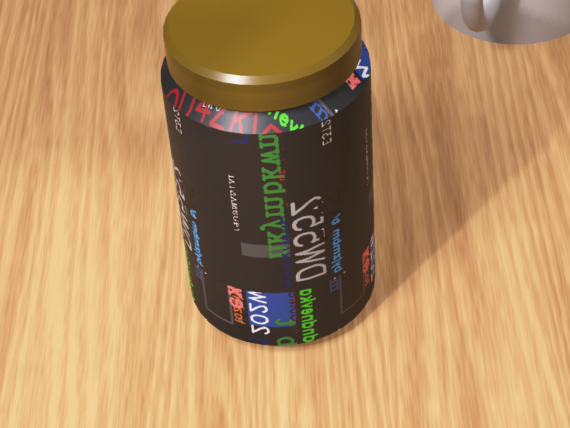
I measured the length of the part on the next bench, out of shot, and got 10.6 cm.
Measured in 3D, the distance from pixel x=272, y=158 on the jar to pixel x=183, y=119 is 3.3 cm.
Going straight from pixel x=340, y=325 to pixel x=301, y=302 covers 2.5 cm.
